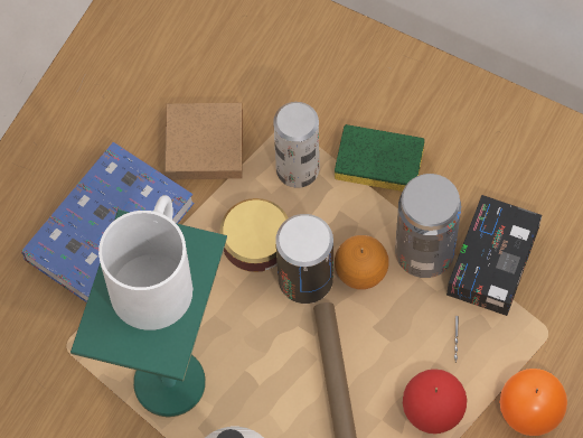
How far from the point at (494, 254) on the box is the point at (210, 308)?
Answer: Roughly 34 centimetres
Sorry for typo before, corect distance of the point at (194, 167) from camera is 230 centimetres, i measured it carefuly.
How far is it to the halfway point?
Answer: 115 centimetres
